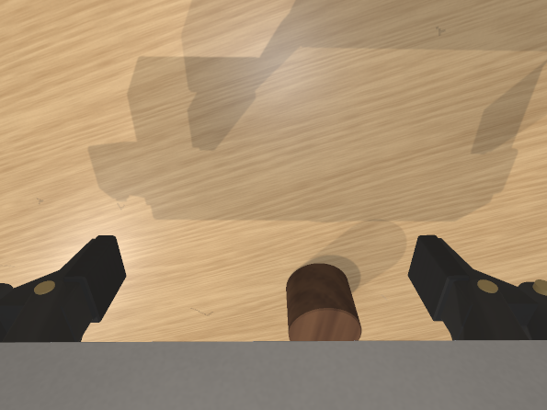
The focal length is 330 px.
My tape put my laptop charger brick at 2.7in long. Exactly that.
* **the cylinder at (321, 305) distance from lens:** 5.4in.
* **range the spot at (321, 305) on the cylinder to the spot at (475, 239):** 3.2in.
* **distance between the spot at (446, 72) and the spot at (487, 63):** 0.6in.
